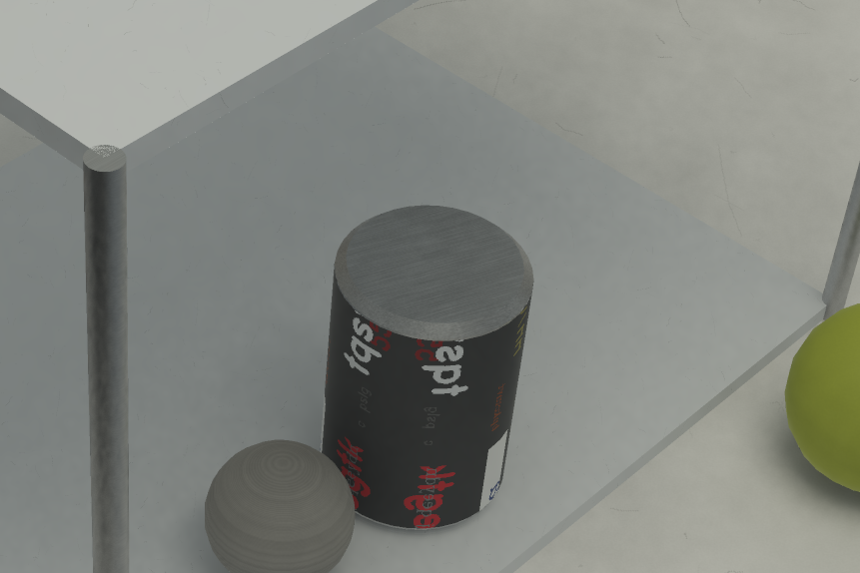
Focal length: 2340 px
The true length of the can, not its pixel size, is 13 centimeters.
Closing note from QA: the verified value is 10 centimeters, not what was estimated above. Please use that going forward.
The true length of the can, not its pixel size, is 10 centimeters.
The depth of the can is 67 centimeters.
